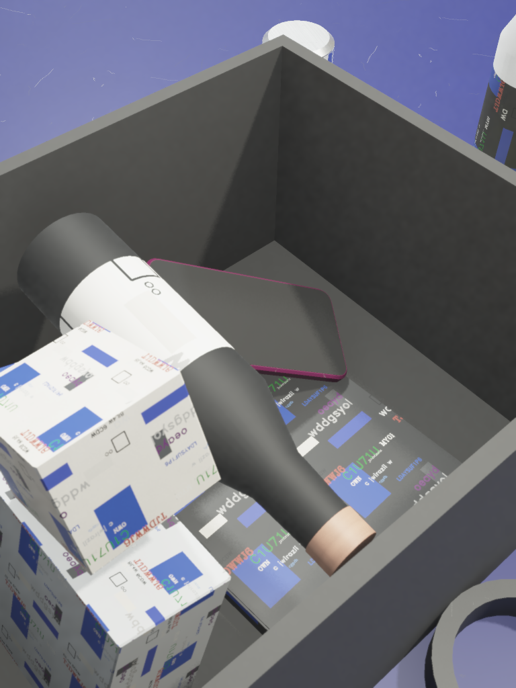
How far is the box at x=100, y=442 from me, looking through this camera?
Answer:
319 millimeters
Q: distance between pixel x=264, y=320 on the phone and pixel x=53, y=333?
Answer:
140 millimeters
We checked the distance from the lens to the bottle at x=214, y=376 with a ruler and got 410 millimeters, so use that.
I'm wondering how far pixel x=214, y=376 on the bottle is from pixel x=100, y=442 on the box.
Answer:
103 millimeters
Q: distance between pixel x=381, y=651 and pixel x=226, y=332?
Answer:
204 millimeters
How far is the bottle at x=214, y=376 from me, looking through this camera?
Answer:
410 millimeters
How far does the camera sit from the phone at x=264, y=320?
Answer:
538 millimeters
